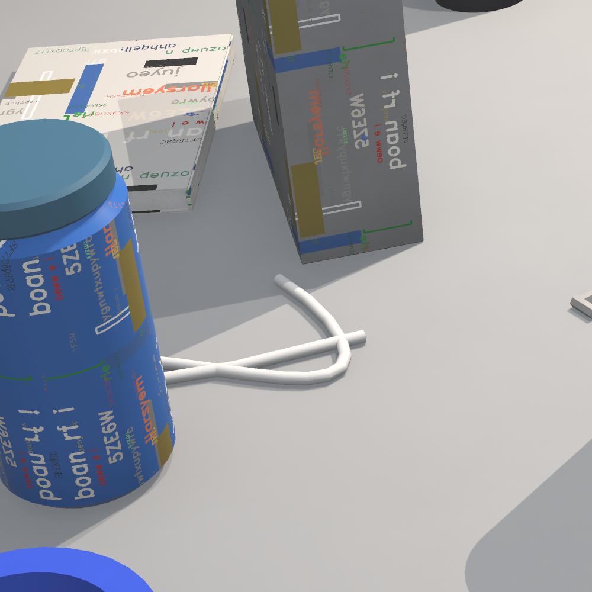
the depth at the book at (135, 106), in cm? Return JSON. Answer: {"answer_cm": 94.8}
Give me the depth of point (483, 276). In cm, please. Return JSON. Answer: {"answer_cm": 78.8}
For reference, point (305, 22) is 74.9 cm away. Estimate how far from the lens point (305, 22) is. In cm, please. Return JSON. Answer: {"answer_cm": 74.9}
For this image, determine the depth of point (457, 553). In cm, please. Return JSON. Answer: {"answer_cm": 63.3}
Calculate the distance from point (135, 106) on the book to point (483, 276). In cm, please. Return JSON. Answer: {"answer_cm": 25.6}
